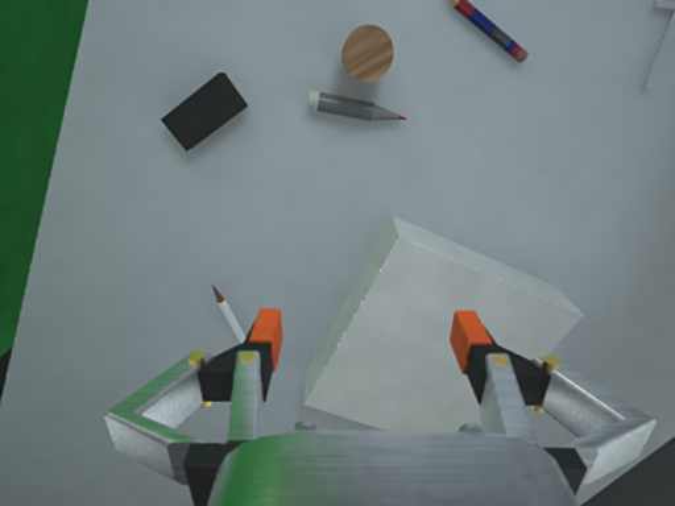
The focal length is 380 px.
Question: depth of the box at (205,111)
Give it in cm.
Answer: approximately 36.3cm

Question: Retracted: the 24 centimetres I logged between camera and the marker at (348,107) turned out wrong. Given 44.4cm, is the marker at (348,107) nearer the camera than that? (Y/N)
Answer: Y

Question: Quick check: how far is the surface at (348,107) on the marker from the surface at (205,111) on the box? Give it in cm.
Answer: approximately 13.6cm

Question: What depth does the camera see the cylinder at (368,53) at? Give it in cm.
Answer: approximately 31.4cm

